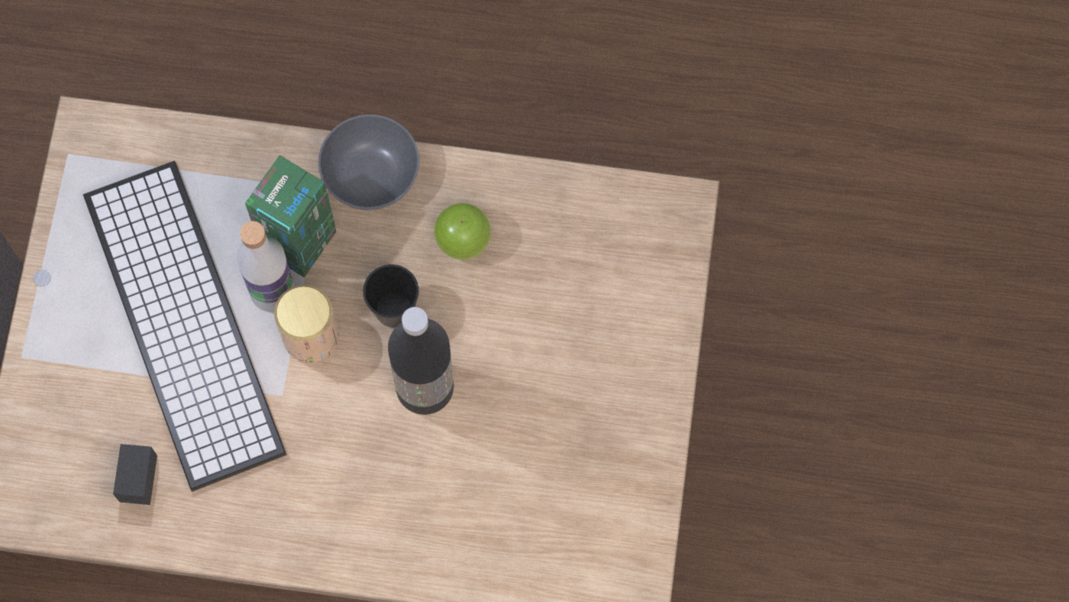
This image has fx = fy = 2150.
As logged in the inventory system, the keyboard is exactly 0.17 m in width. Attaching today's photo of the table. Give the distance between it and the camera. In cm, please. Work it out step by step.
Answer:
True span ~ 17.0 cm (given)
Opposite edges: (137, 343), (230, 307)
Span in pixels = sqrt((230 - 137)**2 + (343 - 307)**2) = 100 px
Distance from the camera = focal length * true span / span in pixels = 2150 * 17.0 / 100 = 365.5 cm
